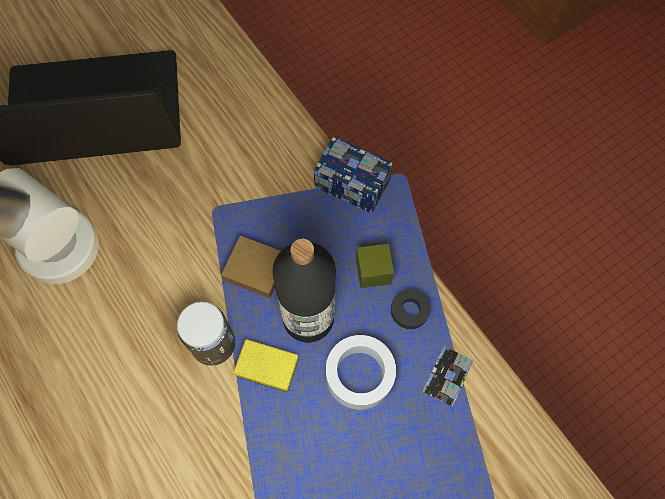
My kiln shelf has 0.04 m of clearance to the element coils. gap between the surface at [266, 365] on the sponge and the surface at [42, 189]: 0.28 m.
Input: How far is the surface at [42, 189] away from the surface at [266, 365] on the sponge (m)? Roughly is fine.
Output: 0.28 m
